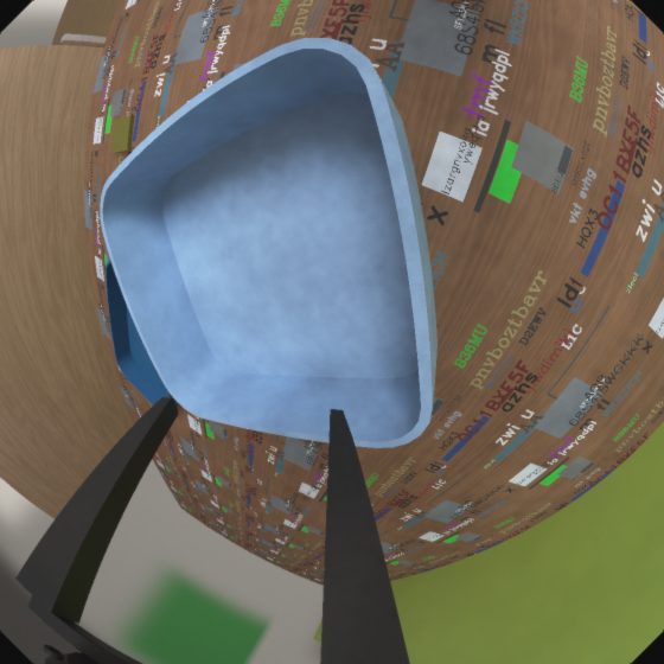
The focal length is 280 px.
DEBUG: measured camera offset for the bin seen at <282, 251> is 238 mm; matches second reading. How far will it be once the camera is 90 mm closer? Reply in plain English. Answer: It works out to 148 mm.
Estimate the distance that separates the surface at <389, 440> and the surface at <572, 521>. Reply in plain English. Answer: Straight line: 376 mm.
